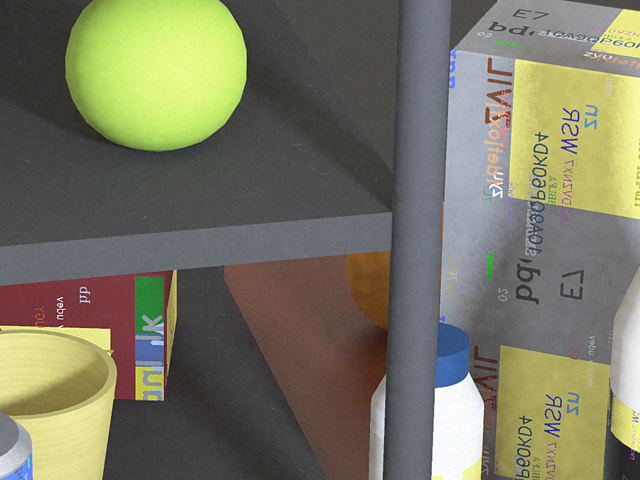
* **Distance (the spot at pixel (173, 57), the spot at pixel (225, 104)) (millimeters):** 29
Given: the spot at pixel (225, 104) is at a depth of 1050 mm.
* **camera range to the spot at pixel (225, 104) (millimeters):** 1050
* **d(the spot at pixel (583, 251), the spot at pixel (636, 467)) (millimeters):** 135
